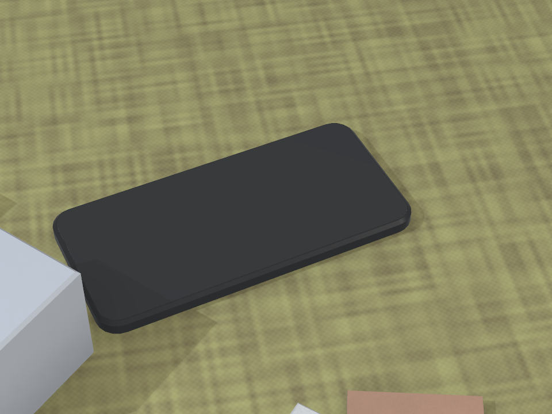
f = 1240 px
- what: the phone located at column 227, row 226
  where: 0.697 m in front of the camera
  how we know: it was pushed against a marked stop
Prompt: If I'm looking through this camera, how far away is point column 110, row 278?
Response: The depth is 0.67 m.

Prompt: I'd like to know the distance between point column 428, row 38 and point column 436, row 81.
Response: 0.044 m

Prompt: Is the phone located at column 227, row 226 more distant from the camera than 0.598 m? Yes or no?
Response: Yes.

